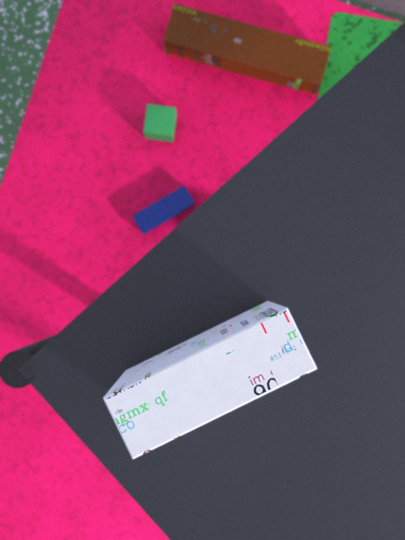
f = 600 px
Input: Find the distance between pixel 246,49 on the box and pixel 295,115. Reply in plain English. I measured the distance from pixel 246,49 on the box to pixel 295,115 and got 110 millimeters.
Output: 110 millimeters
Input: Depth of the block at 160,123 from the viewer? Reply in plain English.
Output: 771 millimeters.
